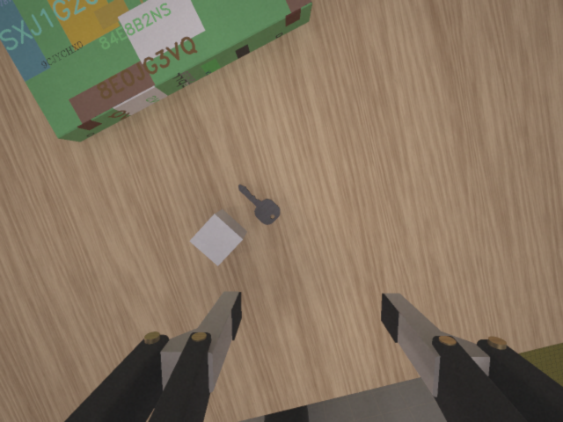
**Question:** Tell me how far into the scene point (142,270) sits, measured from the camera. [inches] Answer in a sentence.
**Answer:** The depth is 9.9in.

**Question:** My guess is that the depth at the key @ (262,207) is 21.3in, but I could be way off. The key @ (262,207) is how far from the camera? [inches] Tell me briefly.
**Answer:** Approximately 9.5in.

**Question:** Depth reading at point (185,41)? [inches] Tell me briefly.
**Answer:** About 8in from the camera.

